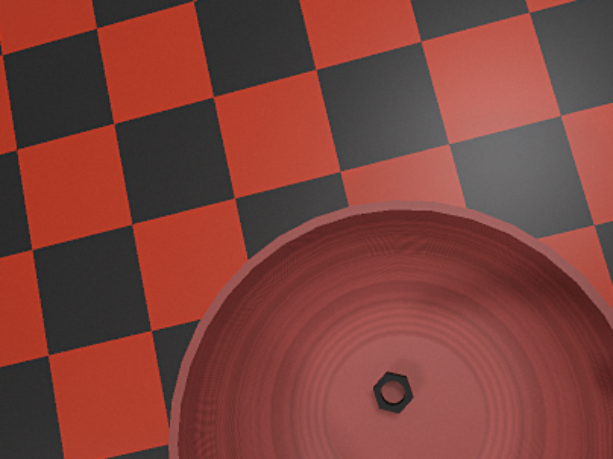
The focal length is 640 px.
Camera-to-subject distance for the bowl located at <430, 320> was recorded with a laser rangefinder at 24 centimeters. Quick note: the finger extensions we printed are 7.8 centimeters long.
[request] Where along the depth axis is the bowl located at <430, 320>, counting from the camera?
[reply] 24 centimeters.
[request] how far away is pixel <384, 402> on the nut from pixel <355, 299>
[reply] 3.9 centimeters.
